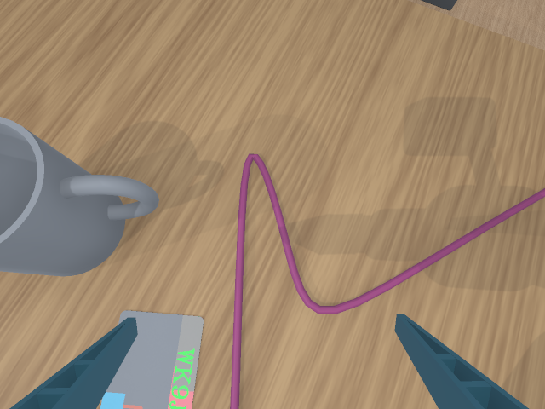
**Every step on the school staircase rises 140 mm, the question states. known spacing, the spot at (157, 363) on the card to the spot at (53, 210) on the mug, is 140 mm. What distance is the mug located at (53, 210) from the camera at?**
The camera is 176 mm from the mug located at (53, 210).

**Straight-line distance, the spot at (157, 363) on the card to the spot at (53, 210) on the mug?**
140 mm

